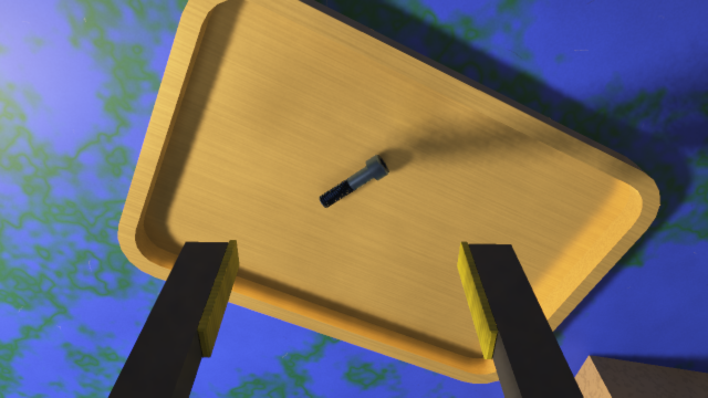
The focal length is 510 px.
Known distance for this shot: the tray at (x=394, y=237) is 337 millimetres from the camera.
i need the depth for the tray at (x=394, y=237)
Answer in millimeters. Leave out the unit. 337
